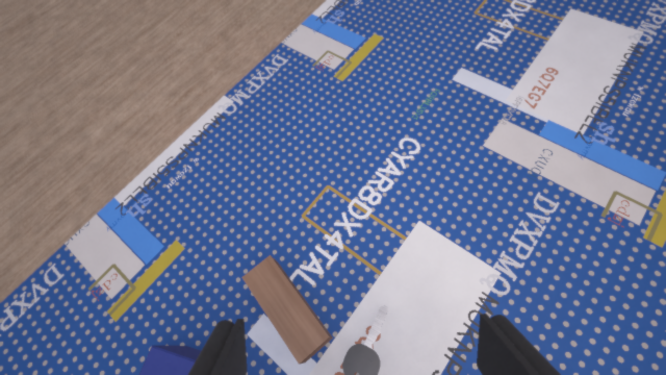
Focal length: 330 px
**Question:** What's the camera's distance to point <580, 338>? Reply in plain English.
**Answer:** That's 9.3 inches.

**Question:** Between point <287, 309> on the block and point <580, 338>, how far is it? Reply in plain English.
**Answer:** About 8.3 inches apart.

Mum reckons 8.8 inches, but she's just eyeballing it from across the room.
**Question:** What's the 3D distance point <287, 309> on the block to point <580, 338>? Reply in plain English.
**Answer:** The distance is about 8.3 inches.

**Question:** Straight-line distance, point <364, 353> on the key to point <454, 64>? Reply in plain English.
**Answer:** About 11.8 inches apart.

